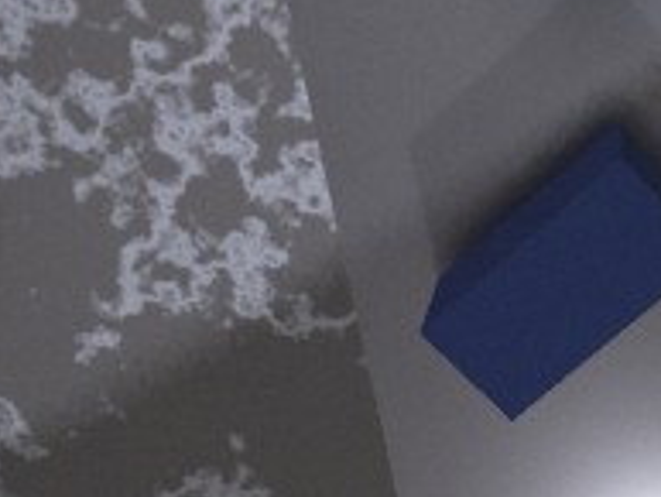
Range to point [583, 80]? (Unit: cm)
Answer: 40.1 centimetres.
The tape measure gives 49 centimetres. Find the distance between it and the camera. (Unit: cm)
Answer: 49 centimetres.
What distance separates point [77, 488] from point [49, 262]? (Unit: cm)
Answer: 12.5 centimetres.
